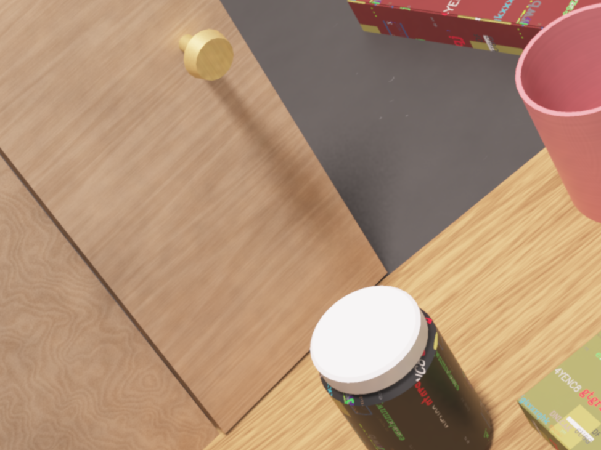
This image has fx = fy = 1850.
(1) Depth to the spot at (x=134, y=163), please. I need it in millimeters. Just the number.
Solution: 1013
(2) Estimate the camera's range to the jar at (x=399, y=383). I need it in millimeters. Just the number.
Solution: 980
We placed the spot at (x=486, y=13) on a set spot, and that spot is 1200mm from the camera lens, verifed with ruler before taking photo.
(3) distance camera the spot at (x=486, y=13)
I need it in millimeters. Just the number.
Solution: 1200
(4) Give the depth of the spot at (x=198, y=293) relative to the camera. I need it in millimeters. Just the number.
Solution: 1039
